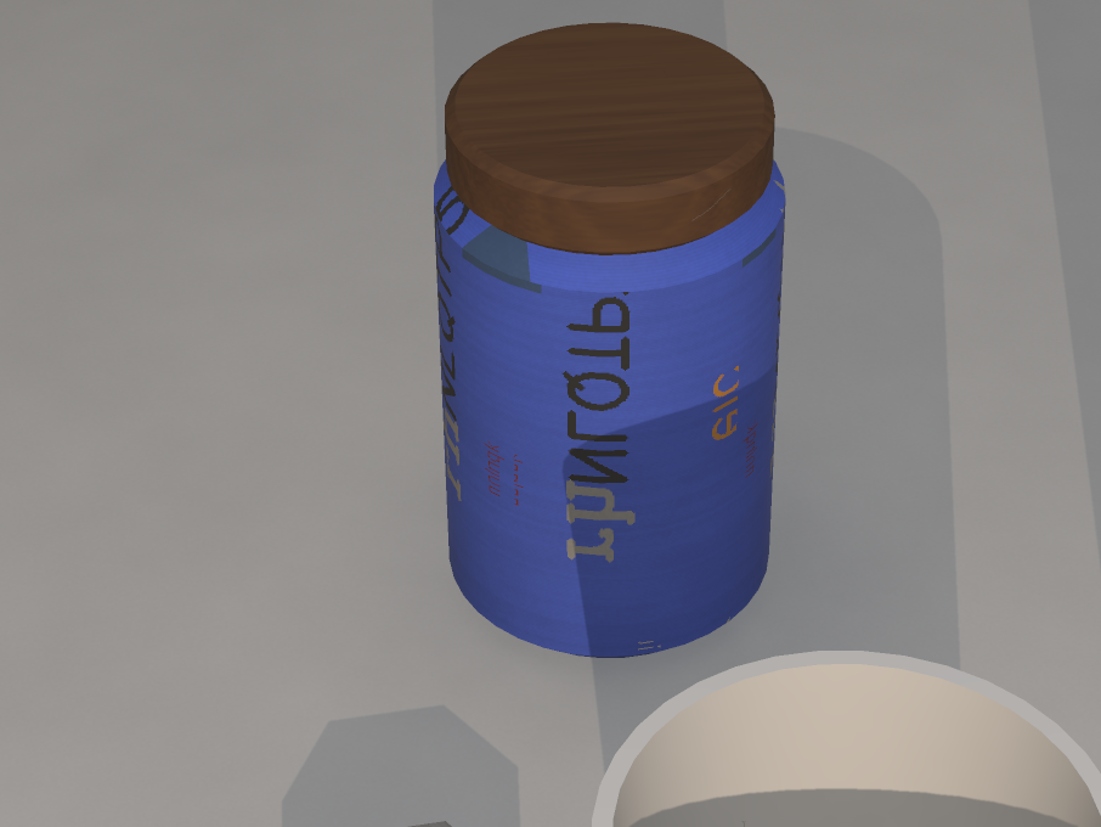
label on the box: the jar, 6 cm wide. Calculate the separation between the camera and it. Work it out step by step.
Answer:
True size ≈ 6.0 cm (your figure)
Endpoints: (440, 340), (778, 340)
Size in the image = 778 - 440 = 338 px
Focal length ≈ 2820 px
Depth = focal length · true size / size in the image = 2820 · 6.0 / 338 = 50.1 cm
